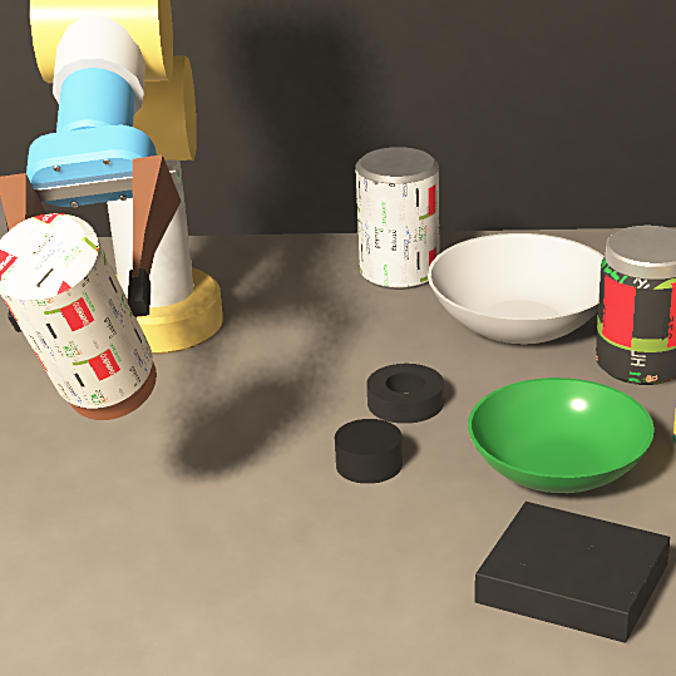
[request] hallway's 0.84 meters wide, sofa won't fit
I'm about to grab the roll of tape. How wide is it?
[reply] Roughly 0.06 meters.
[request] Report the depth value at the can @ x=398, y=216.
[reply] Roughly 1.39 meters.
